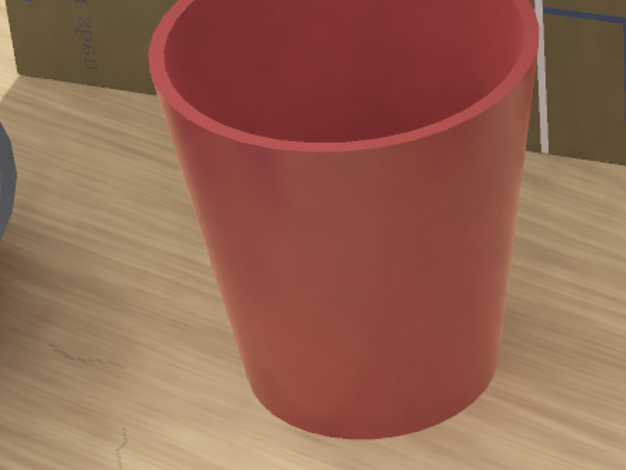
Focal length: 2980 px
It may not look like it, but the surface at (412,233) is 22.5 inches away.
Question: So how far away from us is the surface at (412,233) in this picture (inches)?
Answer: 22.5 inches

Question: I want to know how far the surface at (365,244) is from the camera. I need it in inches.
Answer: About 22.5 inches

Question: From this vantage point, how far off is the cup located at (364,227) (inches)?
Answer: About 22.4 inches

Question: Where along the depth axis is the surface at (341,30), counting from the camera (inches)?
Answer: About 24.5 inches

